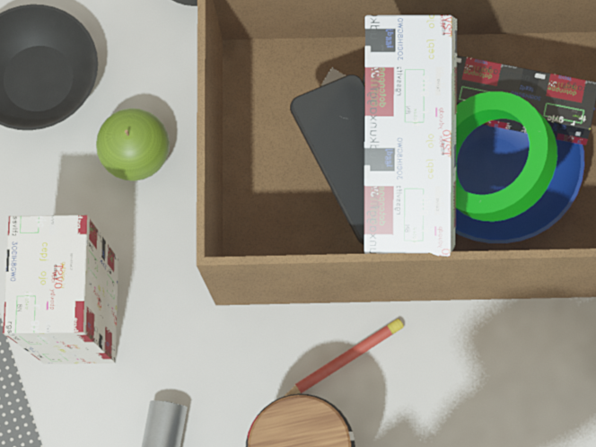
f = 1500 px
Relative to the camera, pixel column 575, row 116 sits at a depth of 50.8 inches.
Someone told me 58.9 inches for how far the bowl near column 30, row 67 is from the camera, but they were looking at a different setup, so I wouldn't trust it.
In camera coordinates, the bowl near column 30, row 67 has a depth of 55.8 inches.
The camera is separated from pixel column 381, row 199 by 47 inches.
